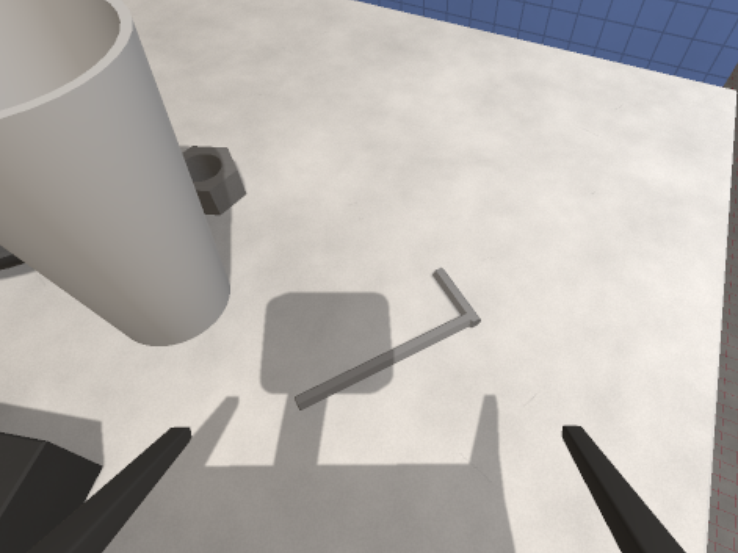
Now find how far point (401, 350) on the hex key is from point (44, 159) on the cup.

128 mm

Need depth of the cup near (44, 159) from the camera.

120 mm

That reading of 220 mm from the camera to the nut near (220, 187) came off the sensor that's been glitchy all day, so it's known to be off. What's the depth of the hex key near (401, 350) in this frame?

189 mm

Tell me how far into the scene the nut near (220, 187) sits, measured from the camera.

239 mm

